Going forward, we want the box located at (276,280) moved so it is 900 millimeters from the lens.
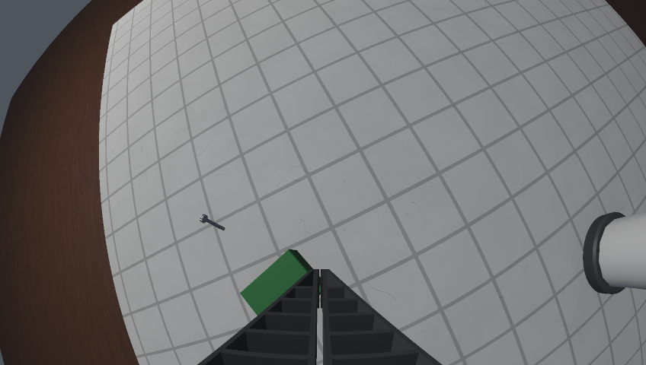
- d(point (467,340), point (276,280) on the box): 185 millimeters.
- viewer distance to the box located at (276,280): 226 millimeters.
